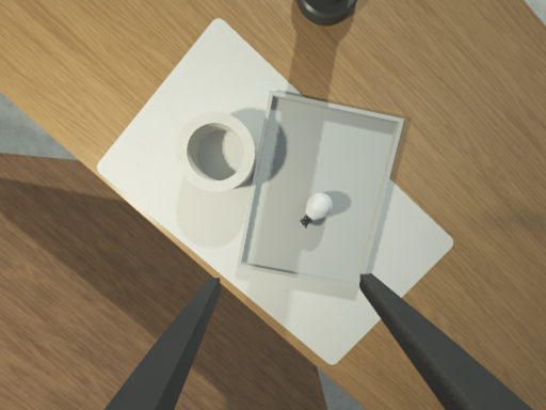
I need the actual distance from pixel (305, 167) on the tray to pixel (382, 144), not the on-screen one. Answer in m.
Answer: 0.121 metres
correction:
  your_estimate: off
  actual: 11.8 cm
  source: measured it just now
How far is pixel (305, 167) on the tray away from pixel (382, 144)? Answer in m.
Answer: 0.118 metres
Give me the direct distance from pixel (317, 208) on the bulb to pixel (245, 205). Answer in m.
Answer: 0.108 metres
